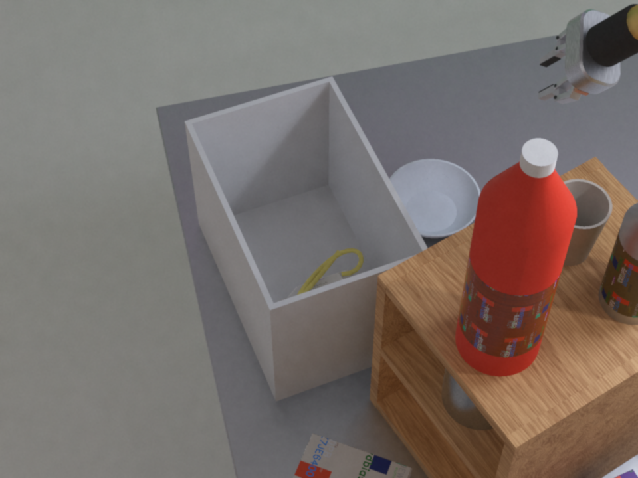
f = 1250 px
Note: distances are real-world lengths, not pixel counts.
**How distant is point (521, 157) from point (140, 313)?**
Around 146.8 cm.

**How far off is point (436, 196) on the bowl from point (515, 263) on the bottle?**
~65.9 cm

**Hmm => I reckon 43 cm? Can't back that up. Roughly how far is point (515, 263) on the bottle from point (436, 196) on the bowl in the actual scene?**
~65.9 cm

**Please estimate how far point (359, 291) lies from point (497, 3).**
160.8 cm

